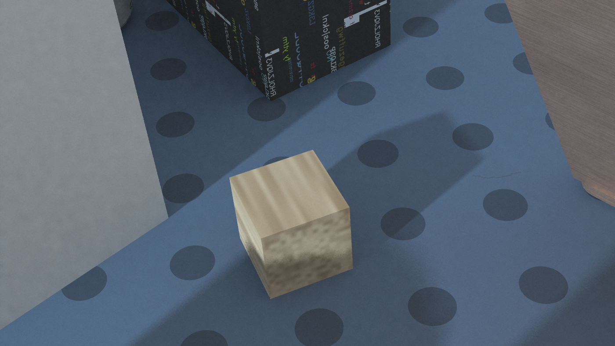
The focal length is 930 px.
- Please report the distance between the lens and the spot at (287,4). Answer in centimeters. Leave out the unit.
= 38.4
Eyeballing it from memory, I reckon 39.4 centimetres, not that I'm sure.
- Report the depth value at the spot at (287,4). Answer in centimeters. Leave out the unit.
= 38.4
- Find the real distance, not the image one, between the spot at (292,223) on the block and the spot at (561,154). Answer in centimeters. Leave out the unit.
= 12.6
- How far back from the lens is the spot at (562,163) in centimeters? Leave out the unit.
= 37.1
